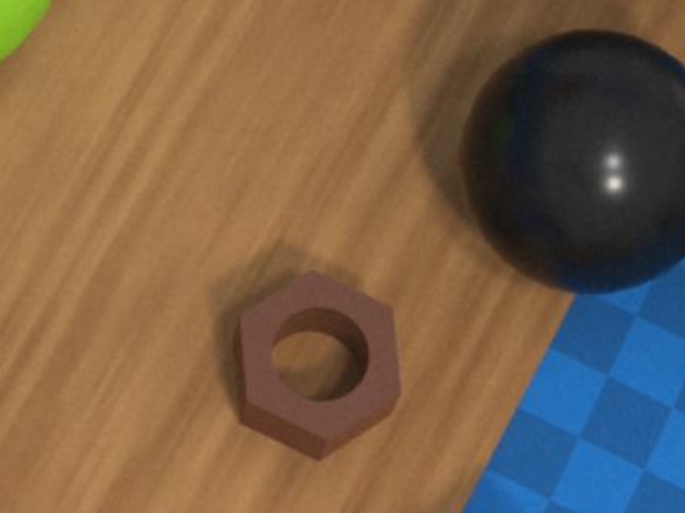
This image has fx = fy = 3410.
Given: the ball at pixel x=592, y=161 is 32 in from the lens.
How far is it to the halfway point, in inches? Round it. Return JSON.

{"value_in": 16}

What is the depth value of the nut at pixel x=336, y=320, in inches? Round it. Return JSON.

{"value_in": 33}

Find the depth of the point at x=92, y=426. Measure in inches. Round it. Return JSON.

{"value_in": 33}

